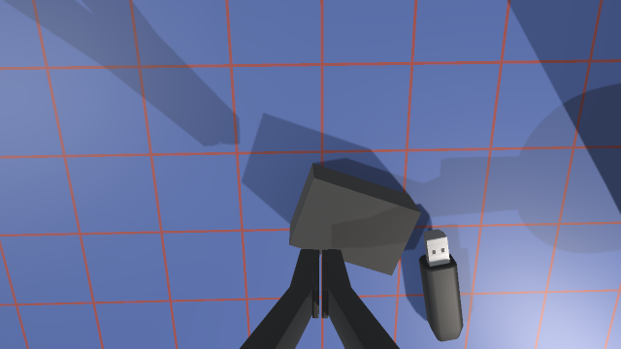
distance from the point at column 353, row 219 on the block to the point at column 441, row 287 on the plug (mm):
49
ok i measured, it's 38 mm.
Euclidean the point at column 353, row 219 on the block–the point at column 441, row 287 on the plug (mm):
38
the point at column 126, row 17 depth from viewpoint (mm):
115
